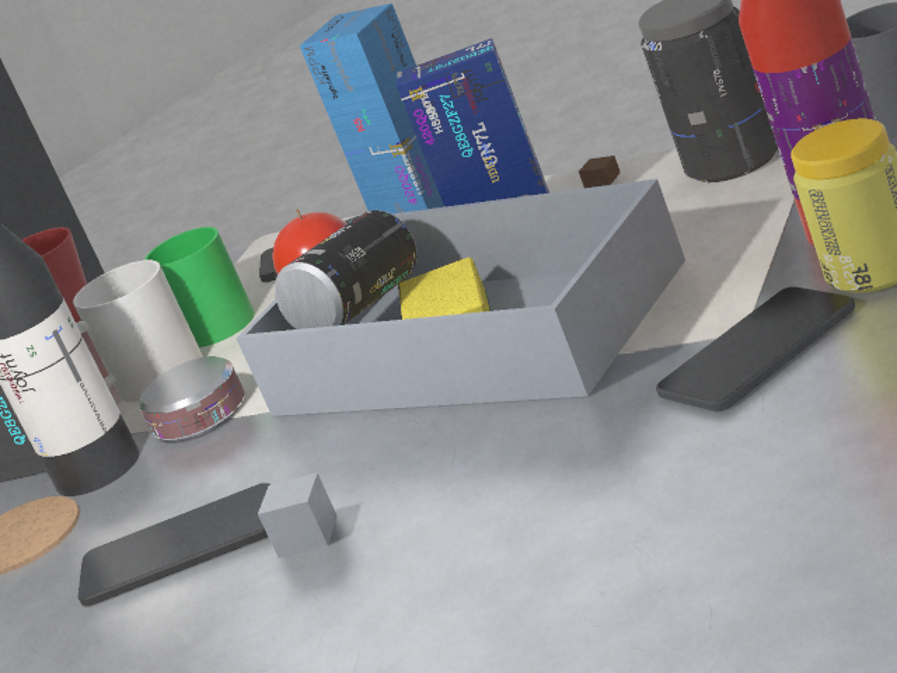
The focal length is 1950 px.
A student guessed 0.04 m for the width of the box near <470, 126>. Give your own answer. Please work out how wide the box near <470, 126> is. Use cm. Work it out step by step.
Depth ~ 166.1 cm
Edge pixels: (423, 151), (519, 115)
Apparent size = sqrt((519 - 423)**2 + (151 - 115)**2) = 103 px
True size = depth * apparent size / focal length = 166.1 * 103 / 1950 = 8.8 cm
